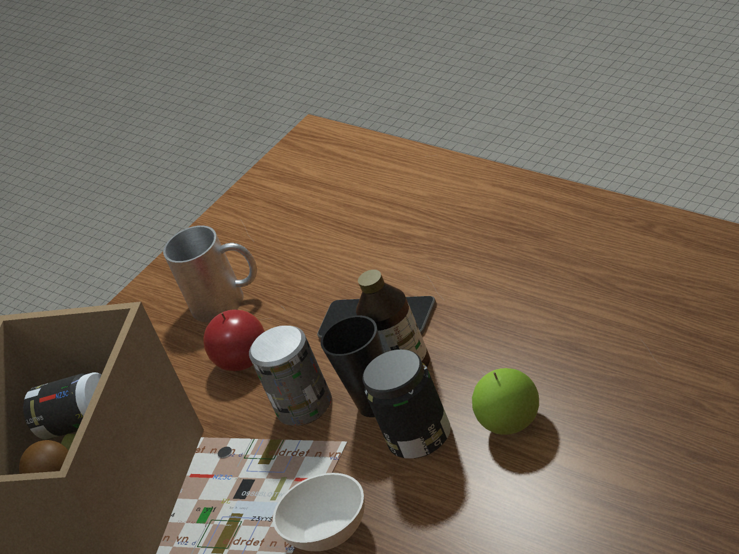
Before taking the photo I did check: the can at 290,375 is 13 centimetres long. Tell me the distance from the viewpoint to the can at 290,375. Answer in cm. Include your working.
True span ≈ 13.0 cm (given)
Edge pixels: (269, 329), (310, 421)
Span in pixels = √((310 - 269)² + (421 - 329)²) = 101 px
Focal length ≈ 2580 px
Distance = focal length · true span / span in pixels = 2580 · 13.0 / 101 = 332.1 cm
